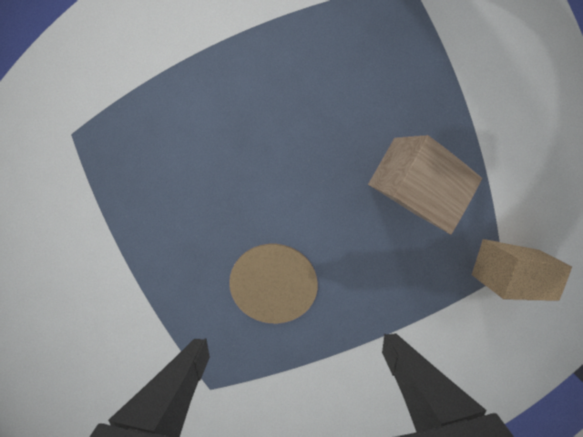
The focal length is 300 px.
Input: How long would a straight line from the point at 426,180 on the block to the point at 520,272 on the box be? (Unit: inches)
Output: 6.2 inches
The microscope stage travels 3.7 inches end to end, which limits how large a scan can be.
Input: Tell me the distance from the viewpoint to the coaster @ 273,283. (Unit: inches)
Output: 11.7 inches
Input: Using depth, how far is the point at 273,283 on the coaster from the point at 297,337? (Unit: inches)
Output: 3 inches
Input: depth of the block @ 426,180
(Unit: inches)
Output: 8 inches
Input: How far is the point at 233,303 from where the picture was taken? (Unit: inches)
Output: 12.1 inches
